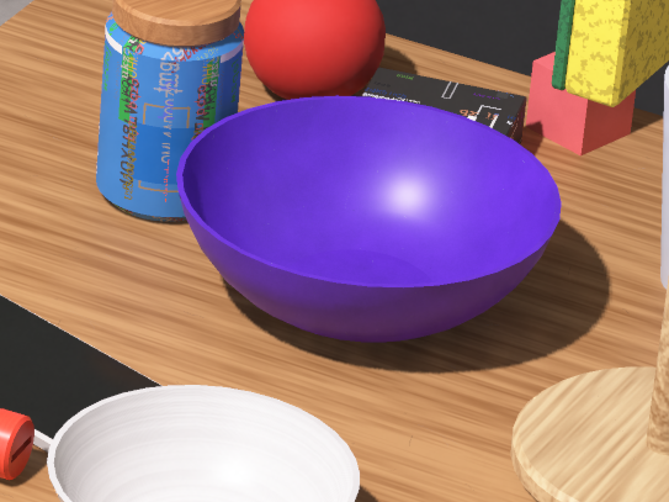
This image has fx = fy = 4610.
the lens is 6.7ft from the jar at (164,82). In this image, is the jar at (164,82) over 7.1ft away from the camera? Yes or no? no
